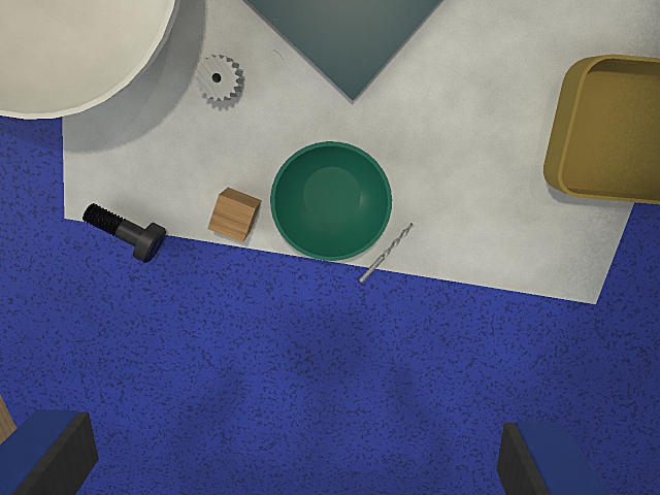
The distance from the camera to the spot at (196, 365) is 40.6 cm.
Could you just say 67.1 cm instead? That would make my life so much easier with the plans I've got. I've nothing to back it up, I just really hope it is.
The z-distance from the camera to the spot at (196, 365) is 40.6 cm.
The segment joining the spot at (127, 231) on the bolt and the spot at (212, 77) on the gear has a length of 13 cm.
